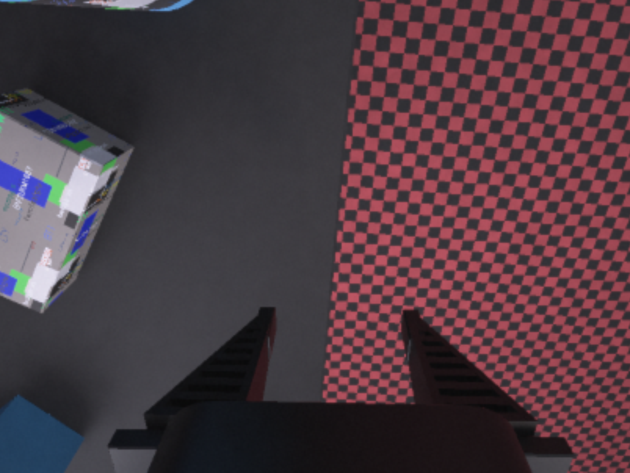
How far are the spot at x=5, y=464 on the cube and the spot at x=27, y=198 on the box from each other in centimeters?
20.8 cm
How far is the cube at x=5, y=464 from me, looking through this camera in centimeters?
30.6 cm
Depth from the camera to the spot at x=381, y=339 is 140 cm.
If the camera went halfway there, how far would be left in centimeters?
70 cm
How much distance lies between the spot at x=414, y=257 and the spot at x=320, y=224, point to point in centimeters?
103.2 cm
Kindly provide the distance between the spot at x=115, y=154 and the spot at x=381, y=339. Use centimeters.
127.7 cm
